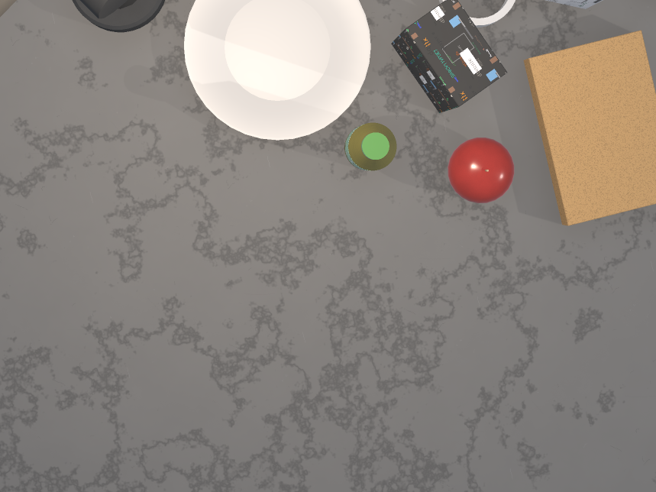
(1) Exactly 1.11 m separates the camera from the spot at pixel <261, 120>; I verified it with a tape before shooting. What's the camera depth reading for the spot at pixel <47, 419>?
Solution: about 1.13 m
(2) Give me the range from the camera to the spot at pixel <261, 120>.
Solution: 1.11 m
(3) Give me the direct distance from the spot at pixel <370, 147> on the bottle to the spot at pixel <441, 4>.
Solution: about 0.13 m
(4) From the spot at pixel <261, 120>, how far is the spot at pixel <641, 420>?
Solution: about 0.45 m
